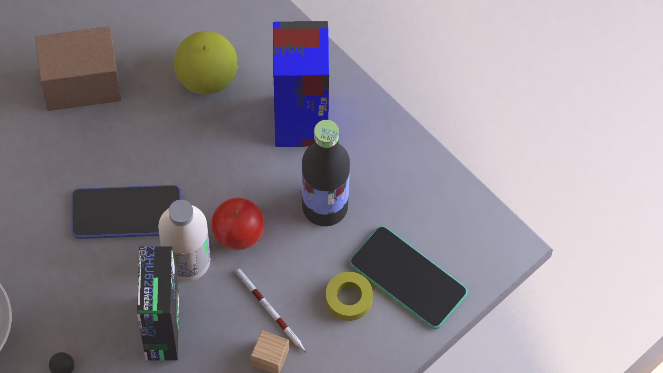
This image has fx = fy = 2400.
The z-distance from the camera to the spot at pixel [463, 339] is 389 cm.
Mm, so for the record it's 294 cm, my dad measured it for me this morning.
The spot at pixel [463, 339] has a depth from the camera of 294 cm.
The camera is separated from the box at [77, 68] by 235 cm.
